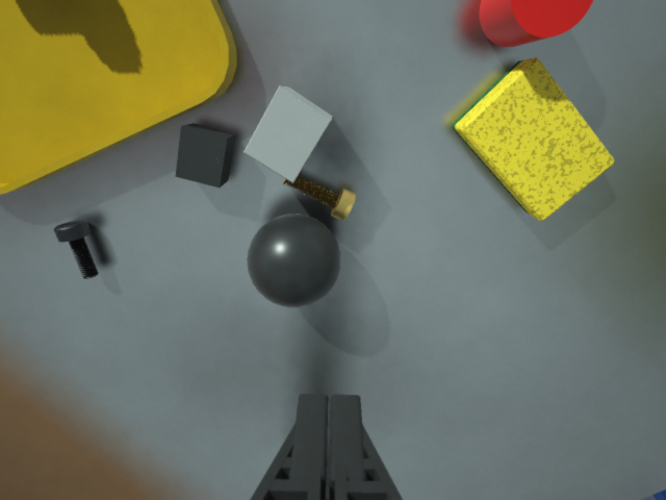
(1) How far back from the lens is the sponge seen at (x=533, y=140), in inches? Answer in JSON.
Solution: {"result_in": 10.4}
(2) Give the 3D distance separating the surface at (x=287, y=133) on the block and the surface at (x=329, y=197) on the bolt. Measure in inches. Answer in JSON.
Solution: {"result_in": 2.6}
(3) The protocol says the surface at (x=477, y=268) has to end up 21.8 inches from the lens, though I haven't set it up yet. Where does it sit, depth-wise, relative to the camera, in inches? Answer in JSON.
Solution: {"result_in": 12.9}
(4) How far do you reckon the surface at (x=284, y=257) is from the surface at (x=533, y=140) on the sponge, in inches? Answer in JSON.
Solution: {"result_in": 7.3}
